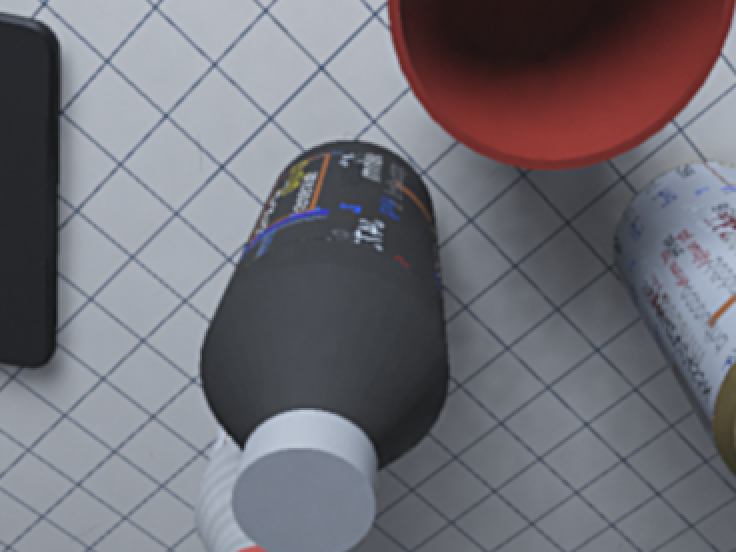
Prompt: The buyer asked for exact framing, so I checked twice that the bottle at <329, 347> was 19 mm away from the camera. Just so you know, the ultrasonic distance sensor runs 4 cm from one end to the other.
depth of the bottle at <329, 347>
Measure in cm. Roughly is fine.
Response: Roughly 19 cm. The 19 mm figure must have the wrong number or unit.

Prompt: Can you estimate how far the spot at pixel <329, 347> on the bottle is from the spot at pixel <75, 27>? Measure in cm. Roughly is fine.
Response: Straight line: 17 cm.

